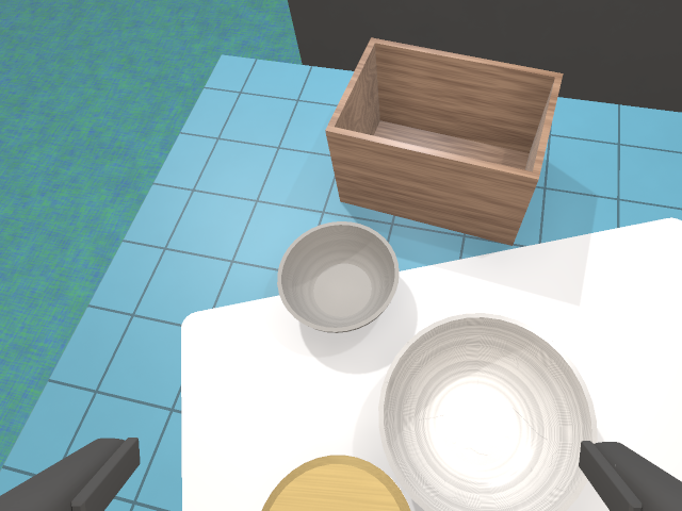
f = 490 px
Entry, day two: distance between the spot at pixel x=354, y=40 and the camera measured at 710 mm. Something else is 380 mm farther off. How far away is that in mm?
That comes to 1090 mm.
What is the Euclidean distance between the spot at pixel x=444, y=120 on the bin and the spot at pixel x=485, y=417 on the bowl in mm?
I get 247 mm.
